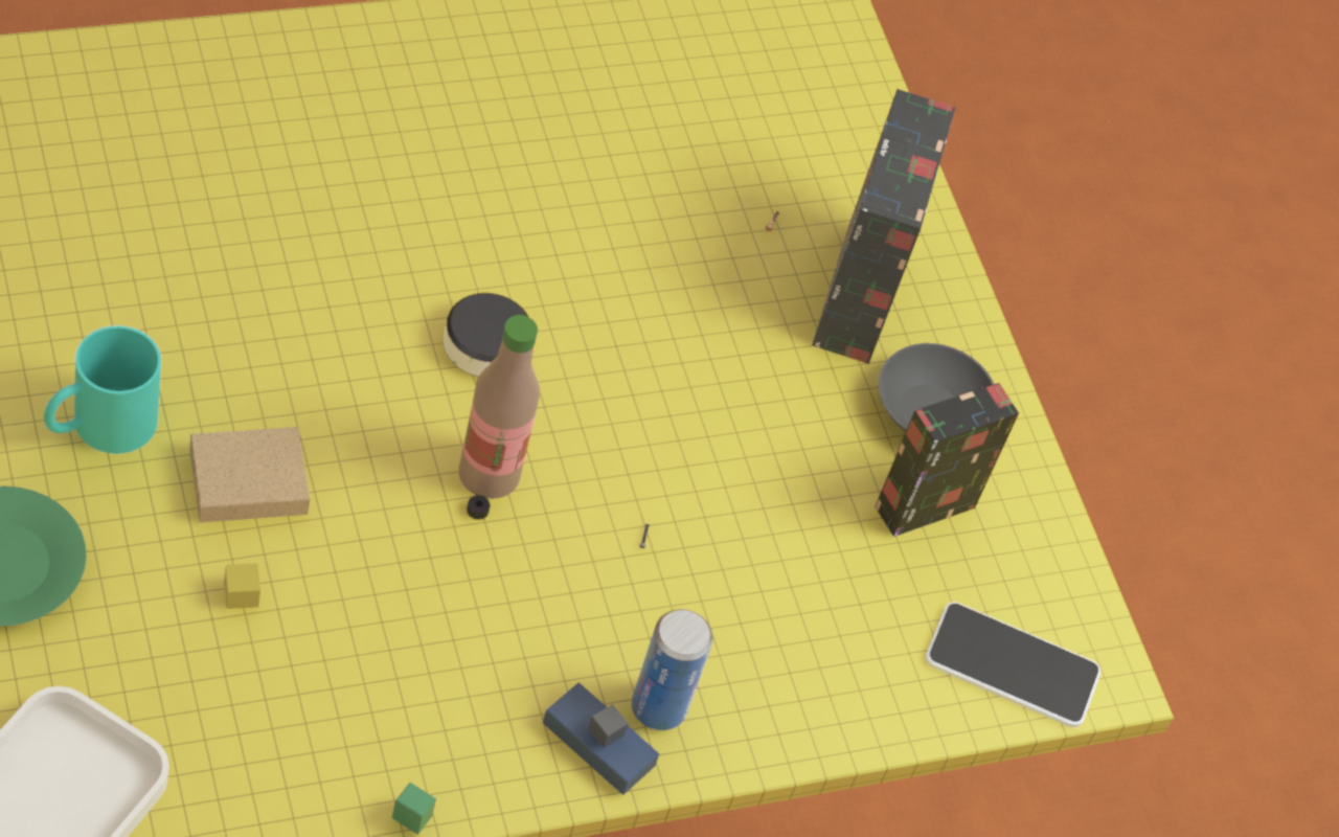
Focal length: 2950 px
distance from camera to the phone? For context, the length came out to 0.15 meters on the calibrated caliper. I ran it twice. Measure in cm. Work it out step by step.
Actual span ~ 15.0 cm (given)
Edges: (936, 631), (1090, 697)
Span in pixels = sqrt((1090 - 936)**2 + (697 - 631)**2) = 168 px
Distance = focal length * actual span / span in pixels = 2950 * 15.0 / 168 = 263.4 cm
